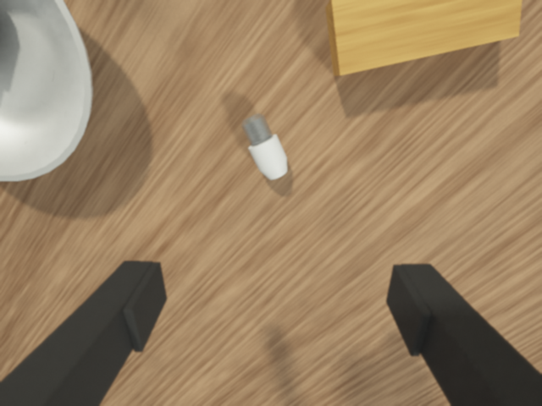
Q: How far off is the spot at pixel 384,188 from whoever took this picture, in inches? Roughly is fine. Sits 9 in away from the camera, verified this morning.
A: 9 in
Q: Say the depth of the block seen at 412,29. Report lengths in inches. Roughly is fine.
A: 7 in
